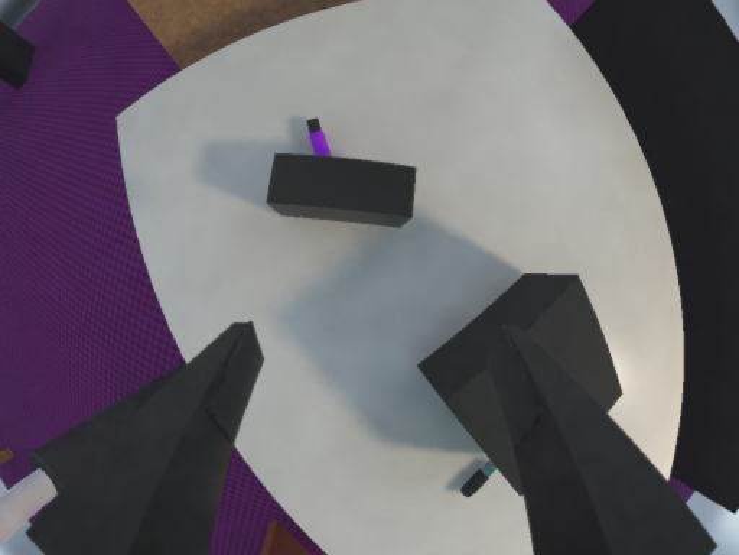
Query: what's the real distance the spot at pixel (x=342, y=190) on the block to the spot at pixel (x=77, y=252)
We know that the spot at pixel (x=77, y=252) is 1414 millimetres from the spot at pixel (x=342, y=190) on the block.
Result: Using the given value, 1414 millimetres.
